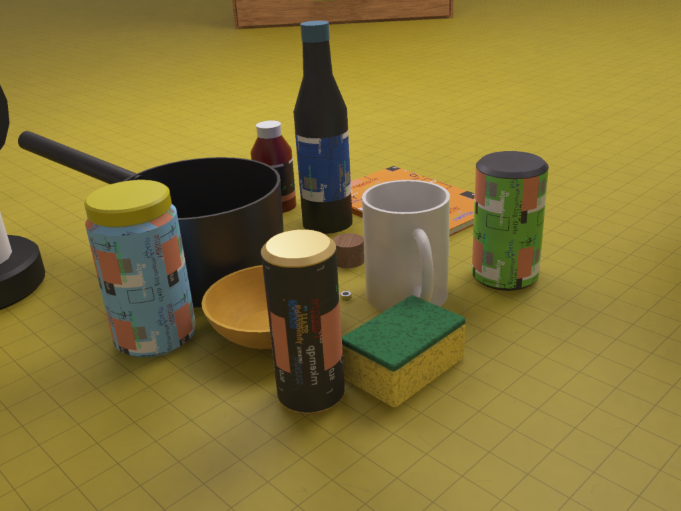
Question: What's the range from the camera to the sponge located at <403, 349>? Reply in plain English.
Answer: Seen from the camera, the sponge located at <403, 349> lies at a depth of 53.6 cm.

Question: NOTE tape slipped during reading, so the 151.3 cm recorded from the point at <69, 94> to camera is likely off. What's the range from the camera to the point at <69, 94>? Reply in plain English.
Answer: The camera sees the point at <69, 94> at a depth of 150.1 cm.

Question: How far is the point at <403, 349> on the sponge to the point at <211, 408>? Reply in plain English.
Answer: Straight-line distance, the point at <403, 349> on the sponge to the point at <211, 408>: 15.7 cm.

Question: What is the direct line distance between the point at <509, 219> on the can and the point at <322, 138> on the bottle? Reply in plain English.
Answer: Measured in 3D, the distance from the point at <509, 219> on the can to the point at <322, 138> on the bottle is 23.3 cm.

